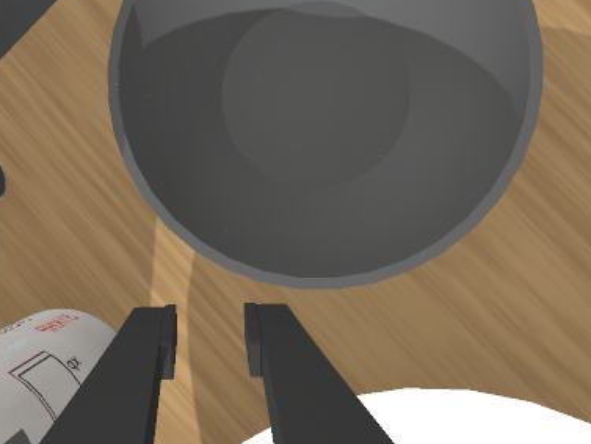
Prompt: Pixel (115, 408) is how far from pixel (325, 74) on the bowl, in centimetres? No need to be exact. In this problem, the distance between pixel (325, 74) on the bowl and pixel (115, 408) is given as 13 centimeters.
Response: 13

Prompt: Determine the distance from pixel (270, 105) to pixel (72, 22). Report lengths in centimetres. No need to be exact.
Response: 7

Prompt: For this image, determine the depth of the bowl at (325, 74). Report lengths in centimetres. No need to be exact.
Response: 19

